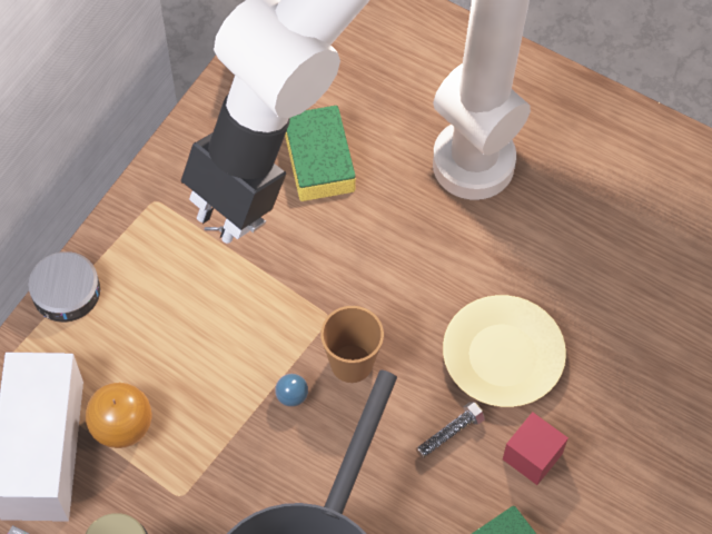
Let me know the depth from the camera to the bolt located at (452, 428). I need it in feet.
6.1 feet
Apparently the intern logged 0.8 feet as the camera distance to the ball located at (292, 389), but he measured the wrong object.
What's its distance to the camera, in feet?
6.1 feet
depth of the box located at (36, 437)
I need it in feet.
5.8 feet
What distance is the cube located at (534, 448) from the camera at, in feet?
5.9 feet
